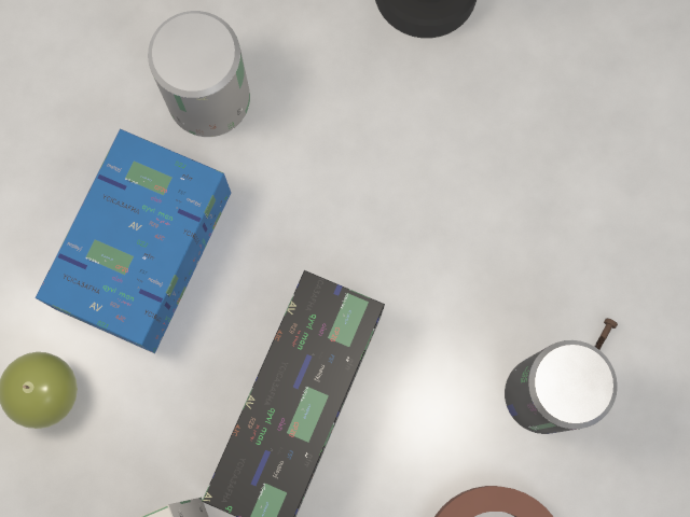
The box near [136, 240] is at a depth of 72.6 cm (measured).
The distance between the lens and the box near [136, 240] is 72.6 cm.
